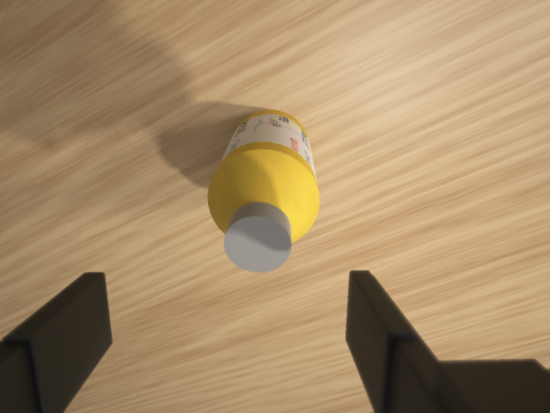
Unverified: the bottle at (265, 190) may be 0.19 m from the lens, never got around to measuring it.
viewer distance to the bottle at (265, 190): 0.159 m.
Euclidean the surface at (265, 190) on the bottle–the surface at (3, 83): 0.231 m.
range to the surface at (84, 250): 0.32 m.
